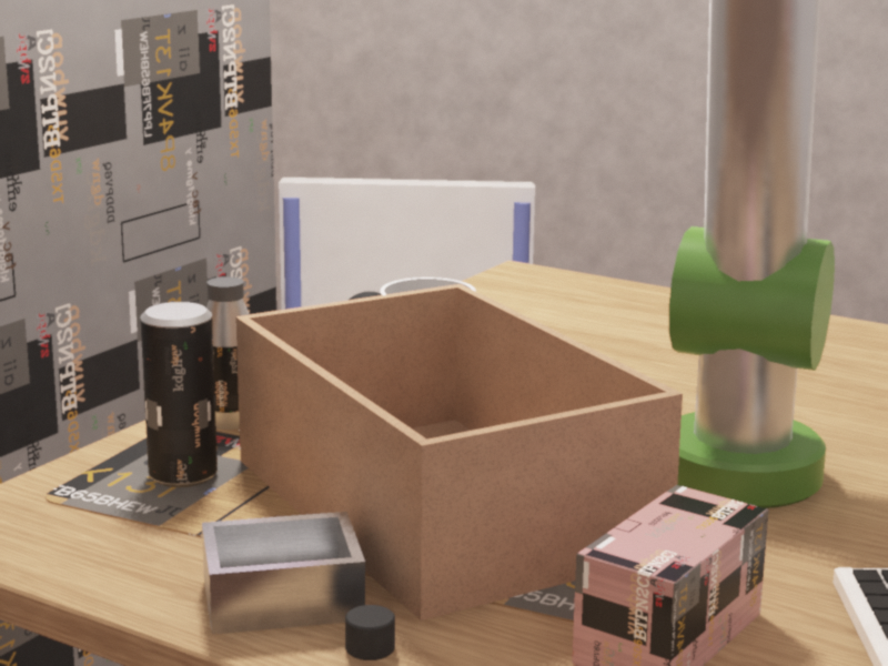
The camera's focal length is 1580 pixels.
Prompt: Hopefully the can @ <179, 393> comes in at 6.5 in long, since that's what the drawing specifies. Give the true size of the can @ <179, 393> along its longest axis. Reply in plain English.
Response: I make the can @ <179, 393> about 5.5 in.

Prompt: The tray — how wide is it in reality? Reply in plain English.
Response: I'd estimate 3.9 in.

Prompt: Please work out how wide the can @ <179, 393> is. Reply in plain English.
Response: I'd estimate 2 in.

